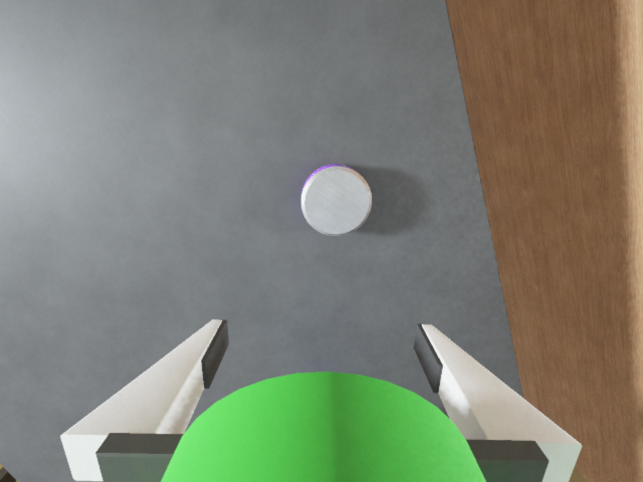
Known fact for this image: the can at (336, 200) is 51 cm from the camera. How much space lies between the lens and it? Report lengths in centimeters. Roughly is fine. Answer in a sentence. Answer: No need to estimate: it's 51 cm.
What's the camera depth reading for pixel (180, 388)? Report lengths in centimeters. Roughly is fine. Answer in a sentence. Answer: The depth is 13 cm.
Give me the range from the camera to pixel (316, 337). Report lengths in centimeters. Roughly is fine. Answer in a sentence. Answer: That's 65 cm.
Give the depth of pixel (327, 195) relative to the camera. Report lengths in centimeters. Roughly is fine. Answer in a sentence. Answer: That's 51 cm.
